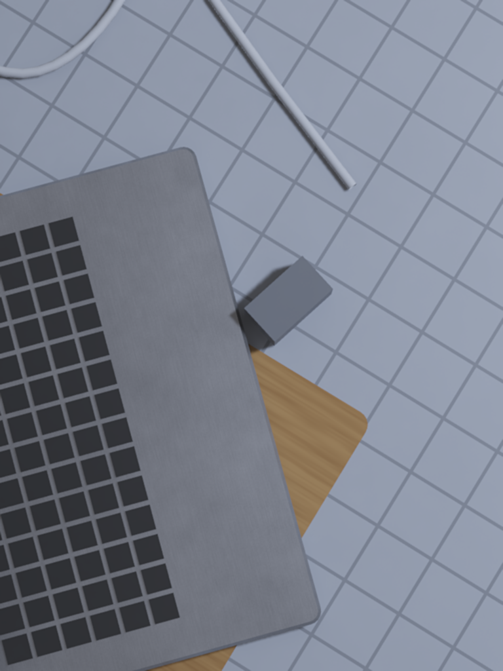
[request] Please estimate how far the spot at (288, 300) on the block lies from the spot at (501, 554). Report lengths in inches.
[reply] roughly 8.3 in
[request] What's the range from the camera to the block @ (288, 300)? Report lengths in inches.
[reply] Looks like 46.9 in.
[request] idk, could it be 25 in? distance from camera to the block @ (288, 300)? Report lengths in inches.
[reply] 46.9 in or so.
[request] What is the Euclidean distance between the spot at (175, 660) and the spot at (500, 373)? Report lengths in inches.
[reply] Roughly 10.8 in in a straight line.
